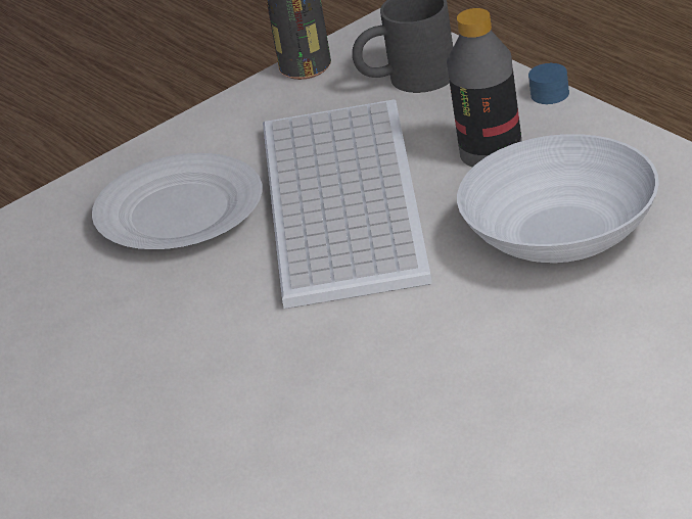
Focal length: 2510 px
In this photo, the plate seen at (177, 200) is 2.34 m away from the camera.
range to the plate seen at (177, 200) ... 2.34 m
